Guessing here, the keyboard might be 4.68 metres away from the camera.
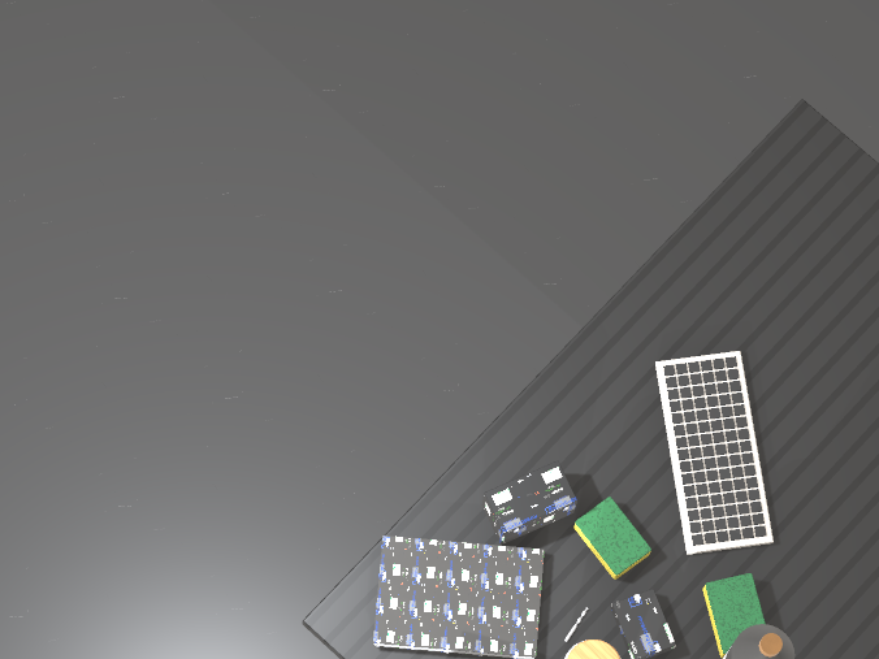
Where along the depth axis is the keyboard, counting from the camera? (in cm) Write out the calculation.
Actual span ≈ 29.9 cm
Endpoints: (698, 356), (730, 547)
Span in pixels = √((730 - 698)² + (547 - 356)²) = 194 px
Focal length ≈ 2690 px
Distance from the camera = focal length × actual span / span in pixels = 2690 × 29.9 / 194 = 414.6 cm
